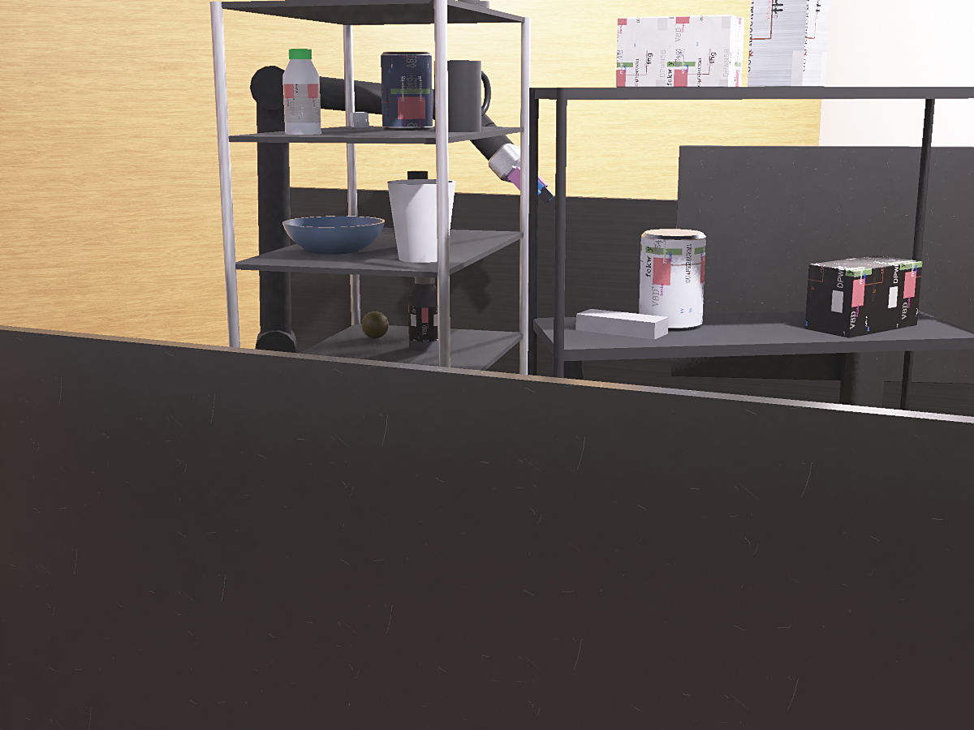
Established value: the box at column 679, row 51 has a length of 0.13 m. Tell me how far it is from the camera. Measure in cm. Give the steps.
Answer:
Physical size: about 13.0 cm (from the question)
Edges: (617, 51), (741, 50)
Size in pixels = sqrt((741 - 617)^2 + (51 - 50)^2) = 124 px
Focal length: about 1160 px
Distance from the camera = focal length * physical size / size in pixels = 1160 * 13.0 / 124 = 121.6 cm
